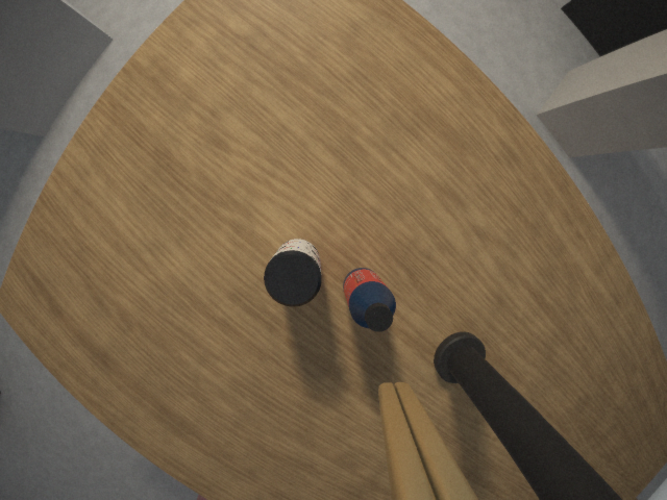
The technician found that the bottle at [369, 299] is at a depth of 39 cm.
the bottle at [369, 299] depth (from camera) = 39 cm
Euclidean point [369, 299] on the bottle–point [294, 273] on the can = 9 cm
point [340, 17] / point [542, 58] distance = 134 cm
